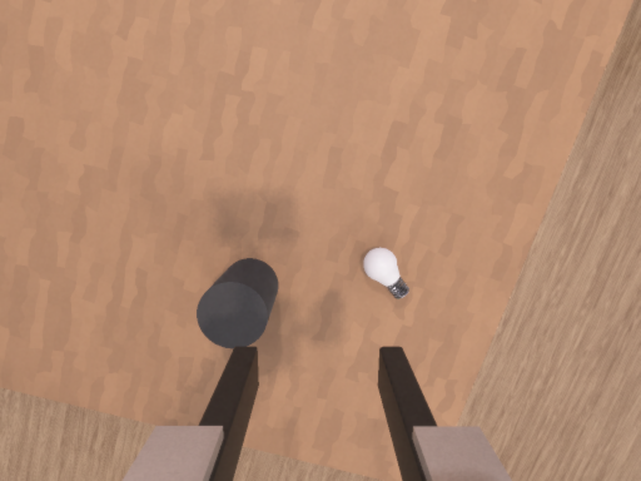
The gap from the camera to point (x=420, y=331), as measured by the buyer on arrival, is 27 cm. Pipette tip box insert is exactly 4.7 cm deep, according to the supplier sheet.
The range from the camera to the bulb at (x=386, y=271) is 23.6 cm.
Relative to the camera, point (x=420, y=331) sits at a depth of 27 cm.
